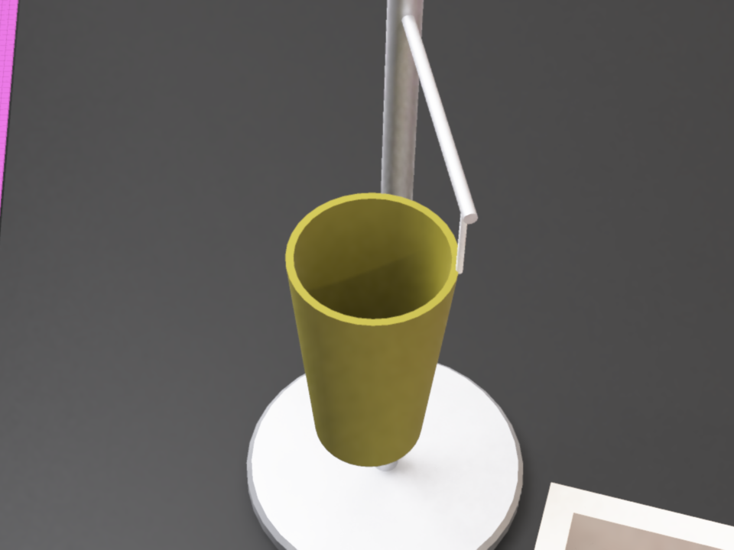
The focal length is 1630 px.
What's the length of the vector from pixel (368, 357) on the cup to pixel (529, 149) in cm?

49.4

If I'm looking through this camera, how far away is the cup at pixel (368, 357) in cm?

60.8

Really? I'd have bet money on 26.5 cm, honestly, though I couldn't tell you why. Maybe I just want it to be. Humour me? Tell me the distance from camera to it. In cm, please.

60.8

